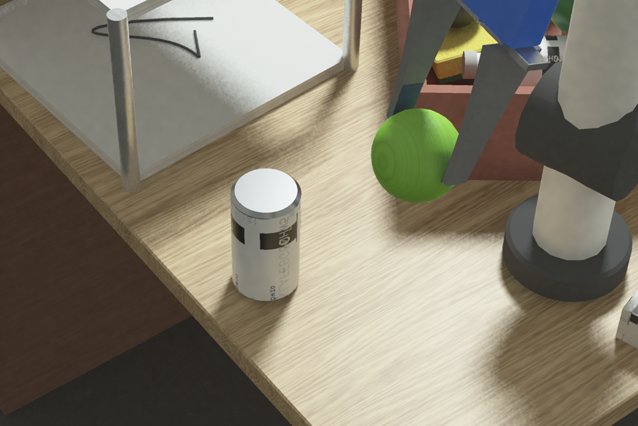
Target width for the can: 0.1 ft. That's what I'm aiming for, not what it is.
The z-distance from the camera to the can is 4.6 ft.
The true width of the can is 0.2 ft.
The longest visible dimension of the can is 0.4 ft.
